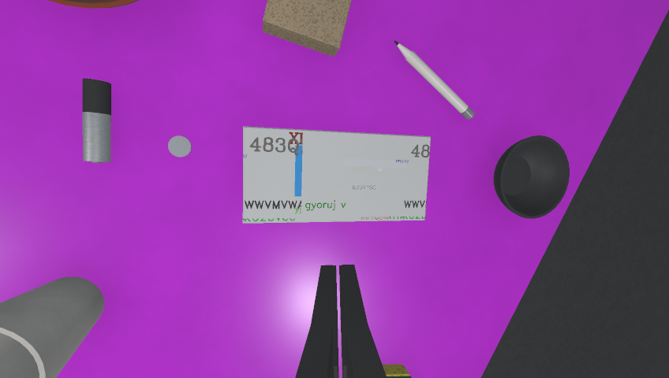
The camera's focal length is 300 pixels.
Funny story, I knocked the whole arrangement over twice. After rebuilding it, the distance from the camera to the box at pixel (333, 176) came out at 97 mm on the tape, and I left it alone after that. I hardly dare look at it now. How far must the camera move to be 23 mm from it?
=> 74 mm
